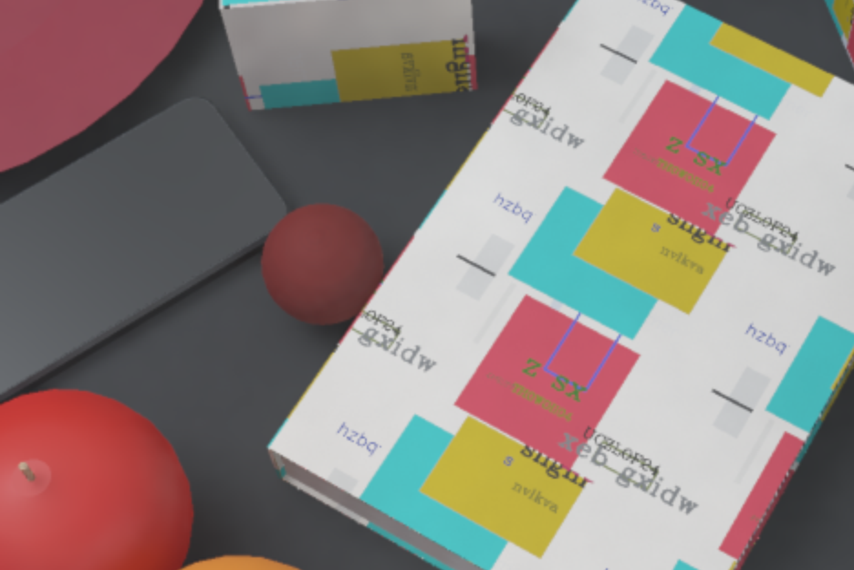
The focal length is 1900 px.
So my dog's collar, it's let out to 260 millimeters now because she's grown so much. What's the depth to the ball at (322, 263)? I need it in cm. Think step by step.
Real size ~ 4.2 cm
Opposite edges: (280, 306), (365, 221)
Size in the image = sqrt((365 - 280)**2 + (306 - 221)**2) = 120 px
Depth = focal length * real size / size in the image = 1900 * 4.2 / 120 = 66.5 cm
